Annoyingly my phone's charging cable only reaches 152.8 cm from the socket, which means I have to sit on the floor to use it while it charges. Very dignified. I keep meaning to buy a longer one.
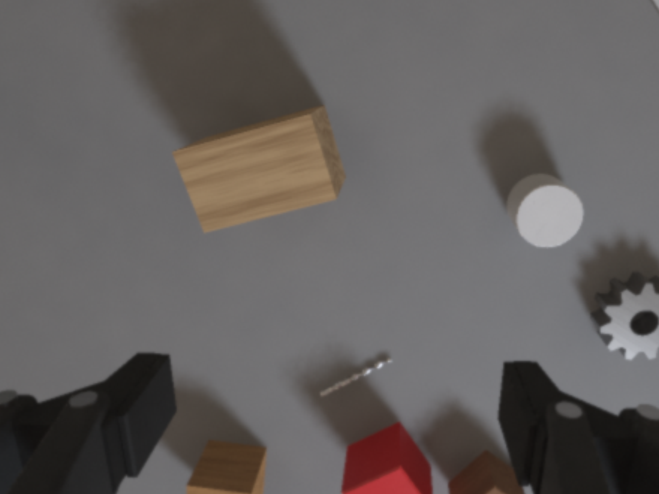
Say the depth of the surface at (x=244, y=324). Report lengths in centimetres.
That's 31.1 cm.
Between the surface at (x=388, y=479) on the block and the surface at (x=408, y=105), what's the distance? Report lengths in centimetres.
About 20.4 cm, straight-line.
